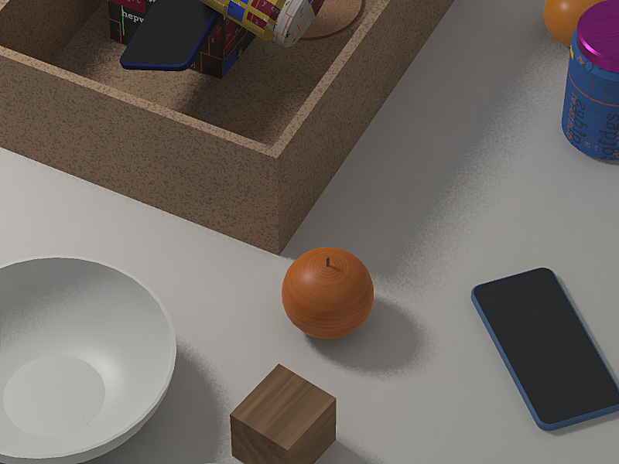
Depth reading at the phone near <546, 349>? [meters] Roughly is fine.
1.7
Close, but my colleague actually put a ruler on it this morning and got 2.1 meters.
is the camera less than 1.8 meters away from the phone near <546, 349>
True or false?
false
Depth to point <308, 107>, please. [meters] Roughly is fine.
2.1
